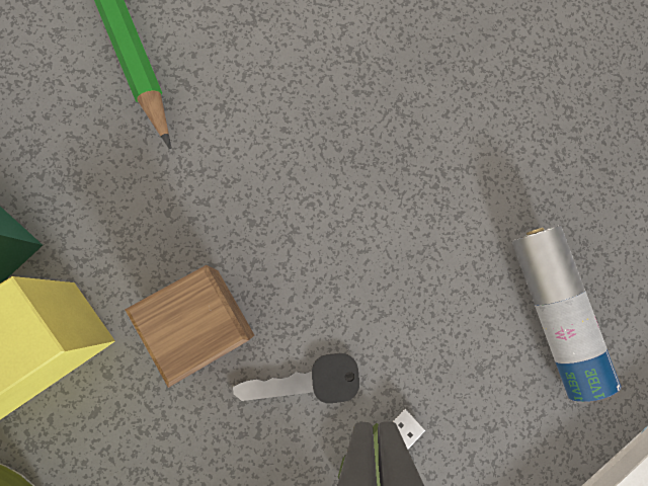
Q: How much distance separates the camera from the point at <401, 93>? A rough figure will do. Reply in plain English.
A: The distance between the lens and the point at <401, 93> is 21 centimeters.
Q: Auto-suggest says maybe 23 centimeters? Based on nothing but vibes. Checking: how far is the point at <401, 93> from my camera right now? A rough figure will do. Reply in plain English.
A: Relative to the camera, the point at <401, 93> sits at a depth of 21 centimeters.
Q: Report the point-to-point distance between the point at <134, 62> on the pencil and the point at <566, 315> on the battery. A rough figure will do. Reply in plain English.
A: Going straight from the point at <134, 62> on the pencil to the point at <566, 315> on the battery covers 20 centimeters.
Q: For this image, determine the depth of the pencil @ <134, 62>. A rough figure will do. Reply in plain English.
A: Seen from the camera, the pencil @ <134, 62> lies at a depth of 20 centimeters.
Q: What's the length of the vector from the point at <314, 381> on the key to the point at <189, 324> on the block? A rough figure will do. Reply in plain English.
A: Measured point to point, the point at <314, 381> on the key and the point at <189, 324> on the block are 6 centimeters apart.
